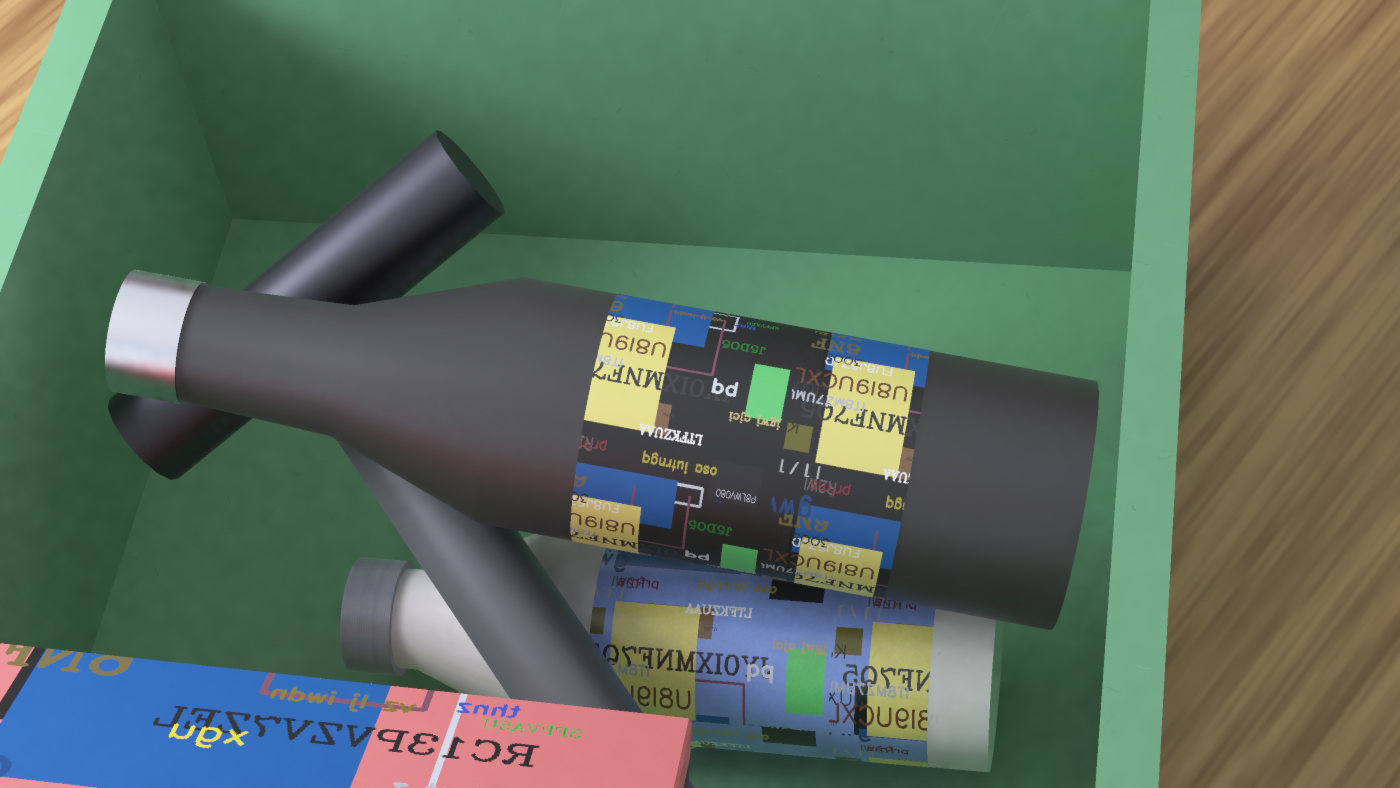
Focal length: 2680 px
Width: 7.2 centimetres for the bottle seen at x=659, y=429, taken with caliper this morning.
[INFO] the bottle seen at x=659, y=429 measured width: 7.2 centimetres
